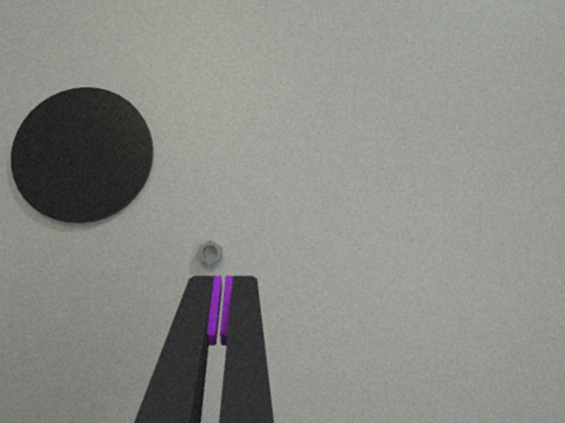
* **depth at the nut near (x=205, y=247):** 9.7 in
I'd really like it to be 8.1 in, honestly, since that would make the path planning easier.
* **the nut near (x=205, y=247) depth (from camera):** 9.7 in
